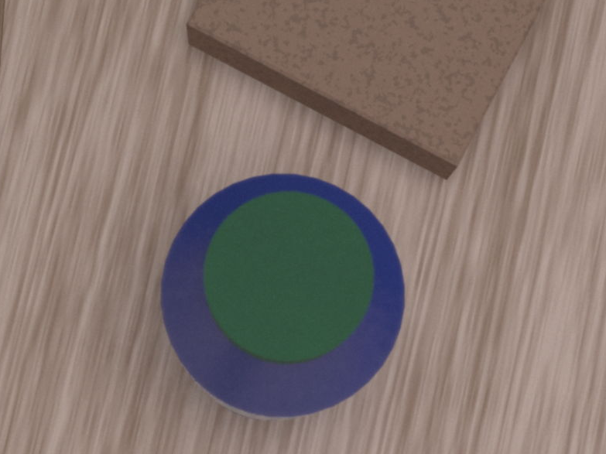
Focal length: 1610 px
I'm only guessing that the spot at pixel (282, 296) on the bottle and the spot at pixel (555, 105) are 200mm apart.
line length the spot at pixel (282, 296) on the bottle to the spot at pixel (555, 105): 153mm
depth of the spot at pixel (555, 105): 412mm
